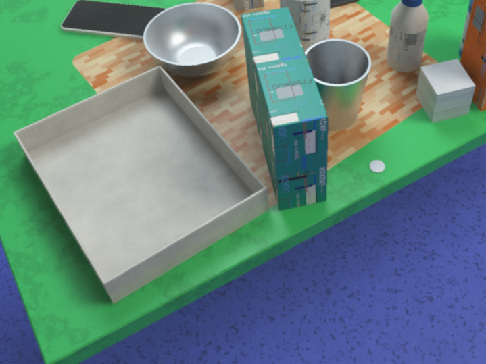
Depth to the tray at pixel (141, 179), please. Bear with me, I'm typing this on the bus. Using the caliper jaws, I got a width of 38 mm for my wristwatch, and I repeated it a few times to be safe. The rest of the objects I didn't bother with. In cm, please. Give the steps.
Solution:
Actual size ≈ 21.4 cm
Opposite edges: (63, 218), (214, 128)
Size in pixels = √((214 - 63)² + (218 - 128)²) = 176 px
Focal length ≈ 660 px
Depth = focal length · actual size / size in pixels = 660 · 21.4 / 176 = 80.2 cm
